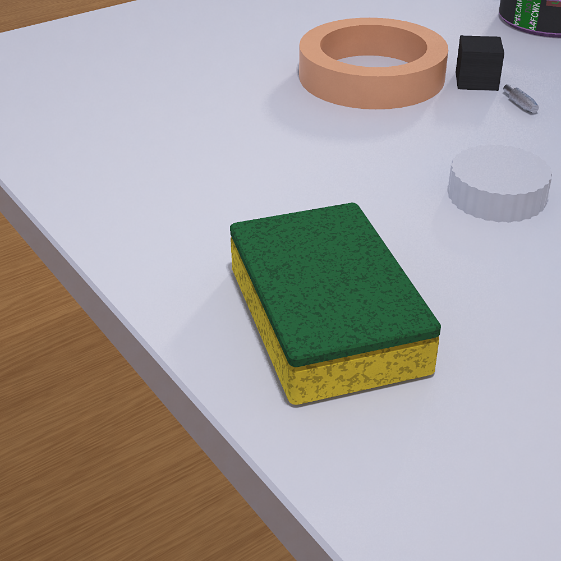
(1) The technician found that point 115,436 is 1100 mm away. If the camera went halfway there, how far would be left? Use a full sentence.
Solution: It works out to 550 mm.
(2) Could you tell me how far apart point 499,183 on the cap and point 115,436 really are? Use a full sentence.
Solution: Point 499,183 on the cap and point 115,436 are 811 mm apart.
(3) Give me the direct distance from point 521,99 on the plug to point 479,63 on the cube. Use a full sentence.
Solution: From point 521,99 on the plug to point 479,63 on the cube it is 33 mm.
